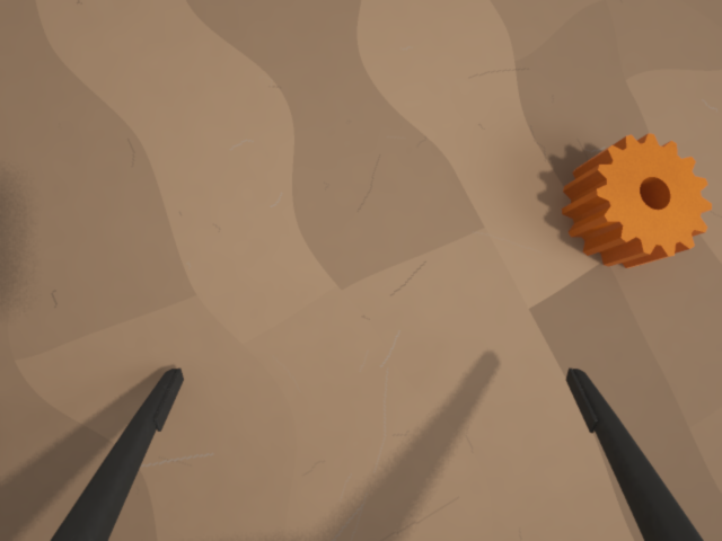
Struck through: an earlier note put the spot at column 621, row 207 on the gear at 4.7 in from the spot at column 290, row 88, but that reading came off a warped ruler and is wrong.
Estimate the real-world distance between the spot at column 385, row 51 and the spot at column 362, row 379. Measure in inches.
~4.2 in
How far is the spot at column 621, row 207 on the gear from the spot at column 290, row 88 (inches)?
~4.2 in
